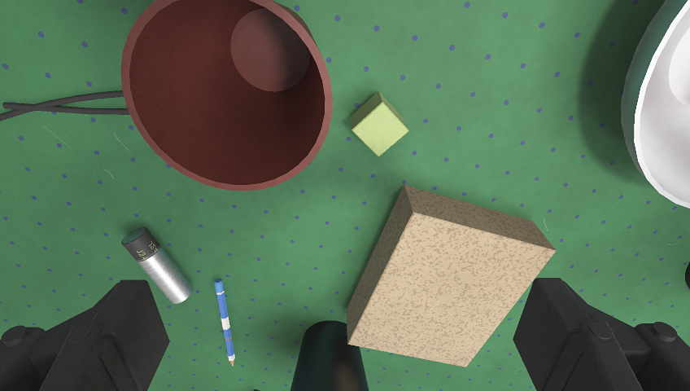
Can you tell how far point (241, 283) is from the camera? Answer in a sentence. It's about 33.9 cm away.
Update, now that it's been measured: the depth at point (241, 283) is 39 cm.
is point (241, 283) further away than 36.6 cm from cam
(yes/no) yes
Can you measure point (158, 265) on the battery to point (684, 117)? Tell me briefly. Straight line: 46.9 cm.
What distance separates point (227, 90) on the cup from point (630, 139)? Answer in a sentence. I get 27.6 cm.
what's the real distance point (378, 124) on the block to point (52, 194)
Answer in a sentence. I get 29.4 cm.
